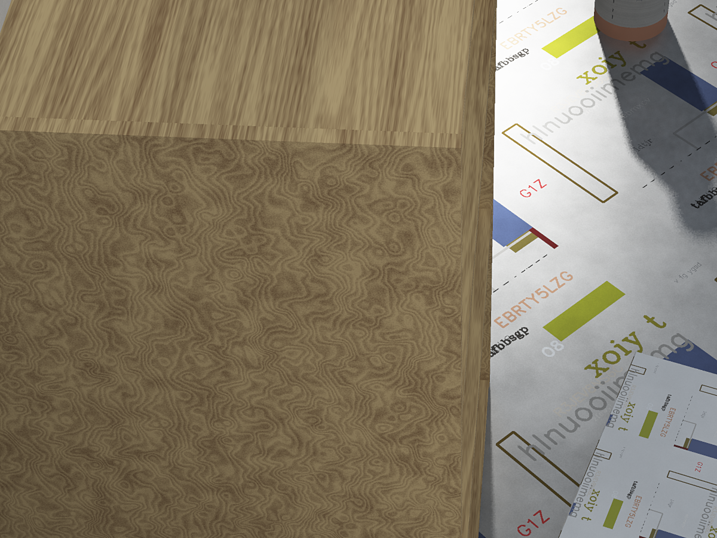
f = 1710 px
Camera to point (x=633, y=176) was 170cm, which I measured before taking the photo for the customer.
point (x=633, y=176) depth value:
170cm
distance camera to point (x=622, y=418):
139cm
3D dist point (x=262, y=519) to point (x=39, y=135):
31cm
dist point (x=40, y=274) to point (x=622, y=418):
65cm
